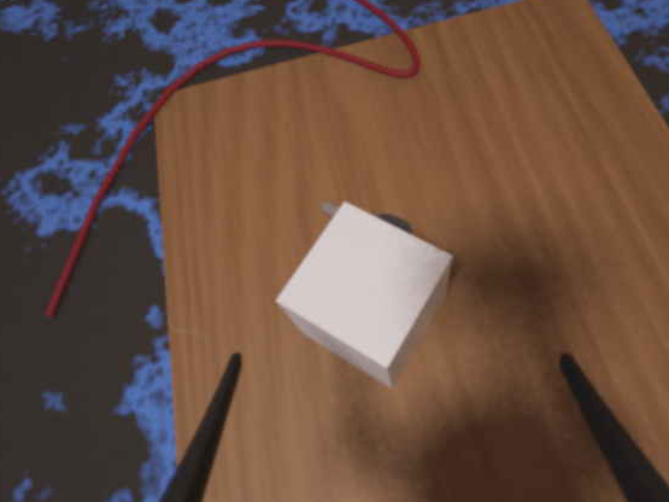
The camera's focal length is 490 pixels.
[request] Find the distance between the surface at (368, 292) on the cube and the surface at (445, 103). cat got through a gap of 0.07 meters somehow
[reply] 0.145 meters
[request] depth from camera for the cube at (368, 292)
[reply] 0.188 meters
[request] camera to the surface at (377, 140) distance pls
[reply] 0.276 meters
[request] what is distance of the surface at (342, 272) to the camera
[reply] 0.193 meters
